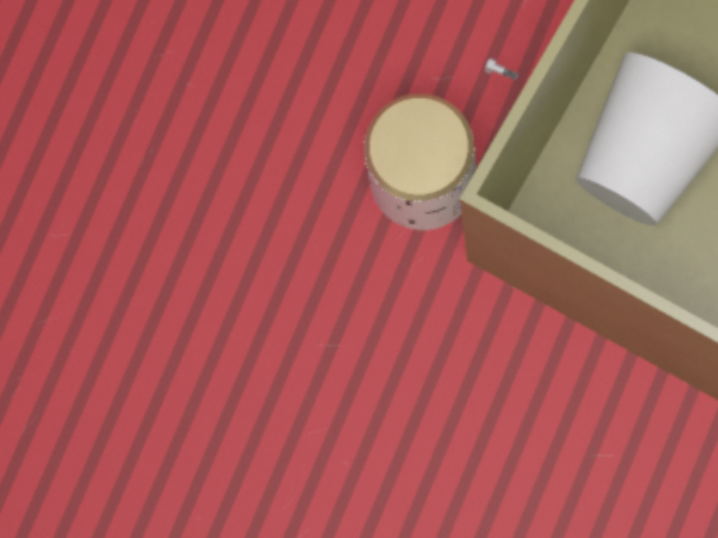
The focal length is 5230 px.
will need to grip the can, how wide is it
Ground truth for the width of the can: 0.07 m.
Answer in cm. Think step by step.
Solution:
Physical size = 7.0 cm (your figure)
There's nothing to calculate: the width is 7.0 cm.
